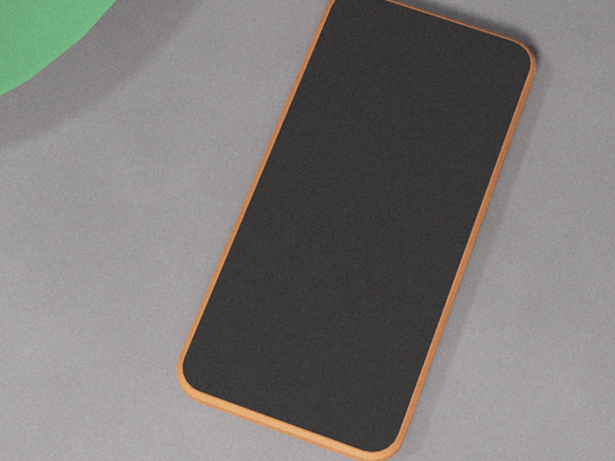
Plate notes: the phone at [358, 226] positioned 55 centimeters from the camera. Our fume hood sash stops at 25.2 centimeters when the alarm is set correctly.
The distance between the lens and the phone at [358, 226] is 55 centimeters.
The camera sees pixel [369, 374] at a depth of 53 centimeters.
